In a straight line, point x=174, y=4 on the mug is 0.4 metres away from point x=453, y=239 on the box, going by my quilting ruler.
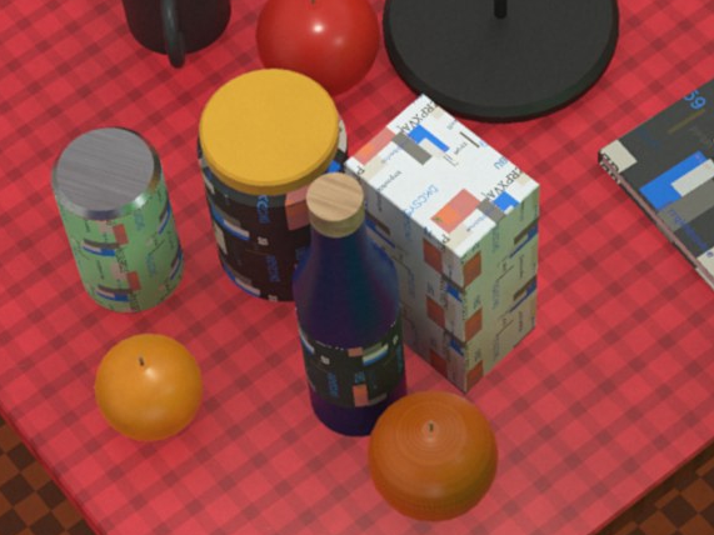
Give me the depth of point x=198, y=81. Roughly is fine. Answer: Approximately 2 metres.
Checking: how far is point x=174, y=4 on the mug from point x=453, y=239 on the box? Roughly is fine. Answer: 0.4 metres.
